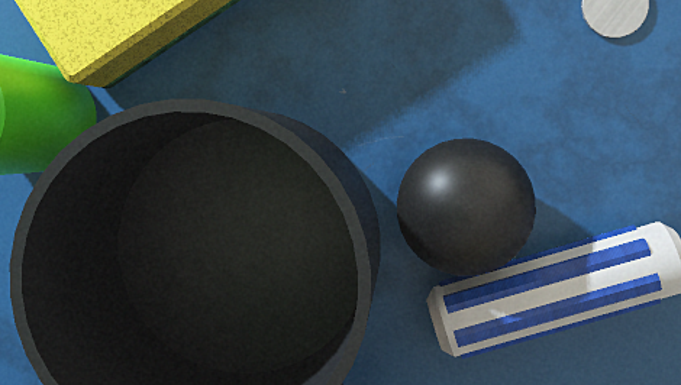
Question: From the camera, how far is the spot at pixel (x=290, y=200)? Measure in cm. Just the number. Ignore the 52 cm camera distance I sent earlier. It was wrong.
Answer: 28.5

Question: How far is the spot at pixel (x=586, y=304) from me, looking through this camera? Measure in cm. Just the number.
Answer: 26.1

